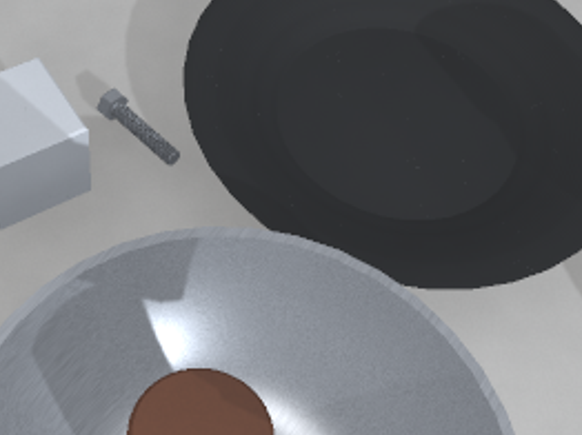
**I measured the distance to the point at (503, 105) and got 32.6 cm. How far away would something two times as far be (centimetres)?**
65.2 cm.

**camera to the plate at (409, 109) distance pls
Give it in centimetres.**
Roughly 31.8 cm.

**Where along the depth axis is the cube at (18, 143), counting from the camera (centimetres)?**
Roughly 24.9 cm.

